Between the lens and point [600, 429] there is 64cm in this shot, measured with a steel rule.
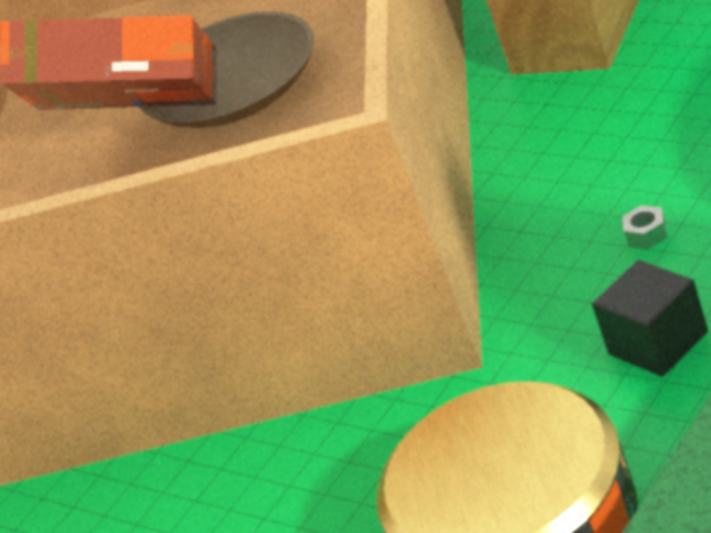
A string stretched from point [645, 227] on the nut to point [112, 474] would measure 23cm.
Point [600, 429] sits 64cm from the camera.
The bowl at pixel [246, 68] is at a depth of 97cm.
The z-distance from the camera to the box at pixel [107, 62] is 87cm.
